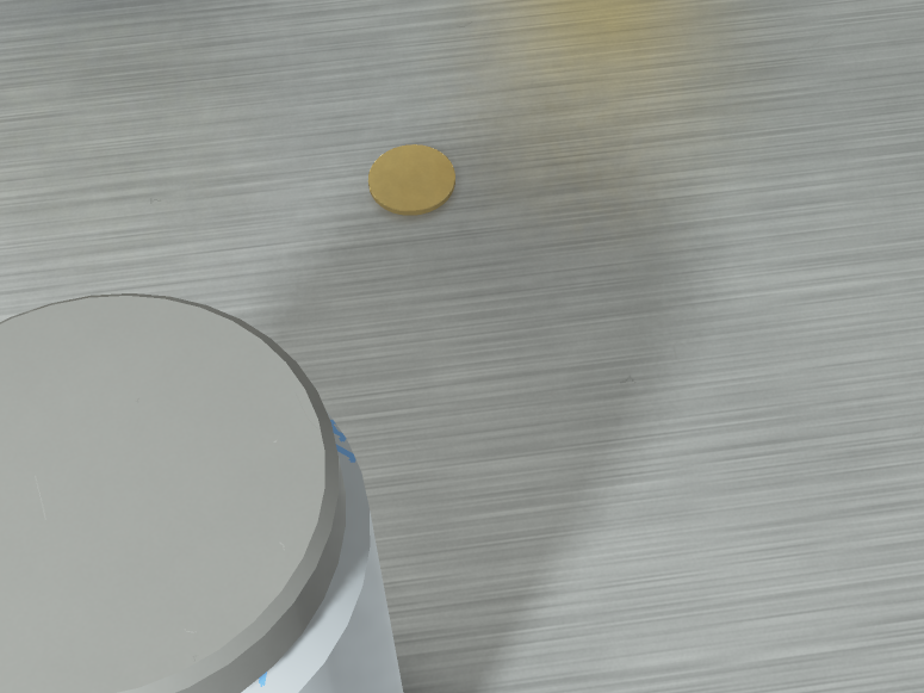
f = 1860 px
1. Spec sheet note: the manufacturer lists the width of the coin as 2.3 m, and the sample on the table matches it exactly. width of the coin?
Roughly 2.3cm. The 2.3 m figure must have the wrong number or unit.
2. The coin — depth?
About 49.2cm
